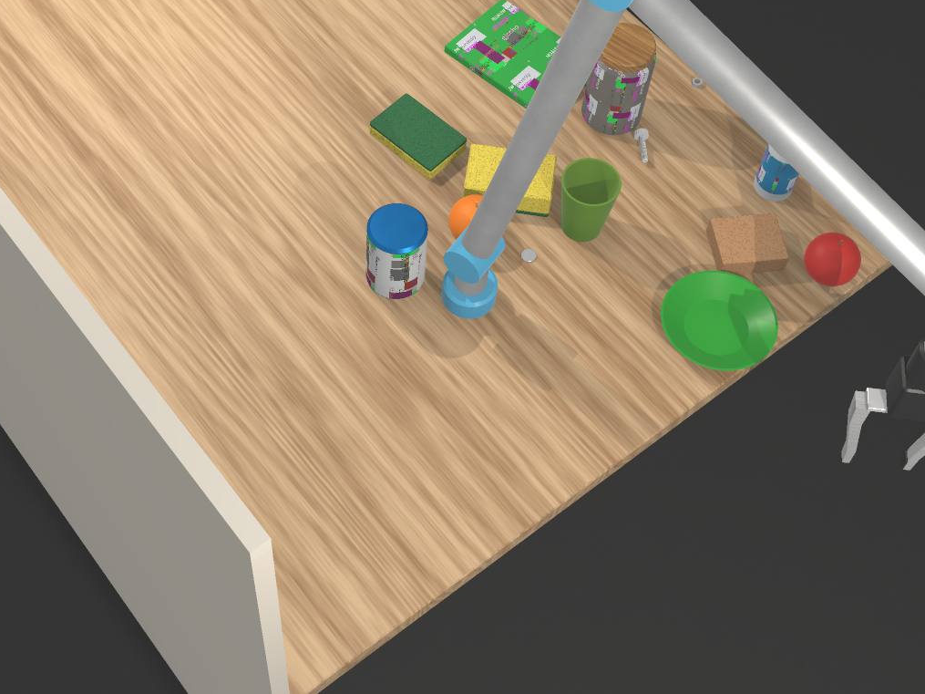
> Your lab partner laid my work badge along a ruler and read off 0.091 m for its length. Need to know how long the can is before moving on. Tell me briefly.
around 0.12 m
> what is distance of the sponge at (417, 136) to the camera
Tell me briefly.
It's 1.93 m away.
